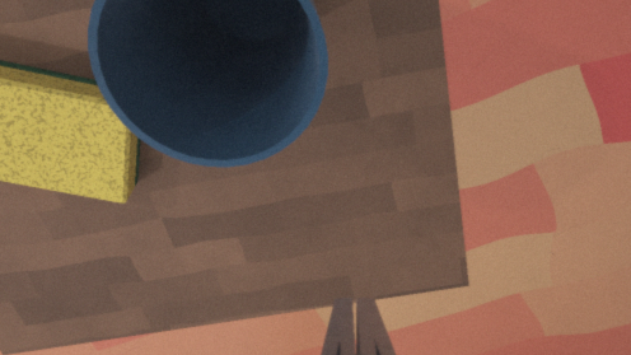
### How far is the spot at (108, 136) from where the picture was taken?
About 31 centimetres from the camera.

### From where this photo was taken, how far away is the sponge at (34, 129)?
Approximately 30.9 centimetres.

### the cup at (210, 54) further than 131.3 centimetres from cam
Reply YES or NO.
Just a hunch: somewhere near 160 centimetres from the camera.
NO.

